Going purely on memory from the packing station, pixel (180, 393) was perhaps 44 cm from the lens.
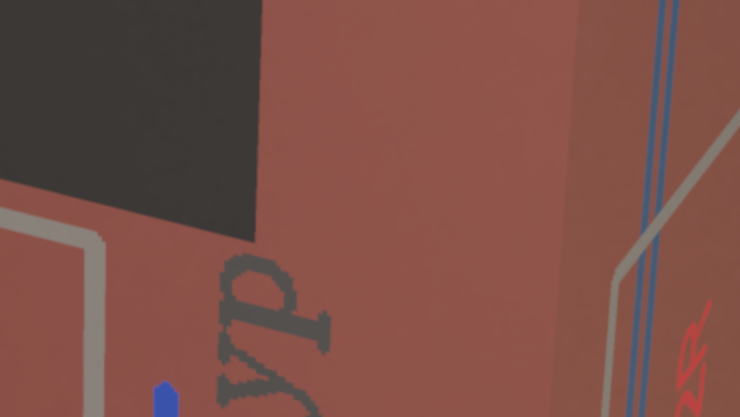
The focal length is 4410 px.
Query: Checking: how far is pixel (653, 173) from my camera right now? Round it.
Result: around 36 cm
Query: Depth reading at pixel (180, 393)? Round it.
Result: around 37 cm
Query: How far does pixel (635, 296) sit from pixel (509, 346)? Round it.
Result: around 2 cm
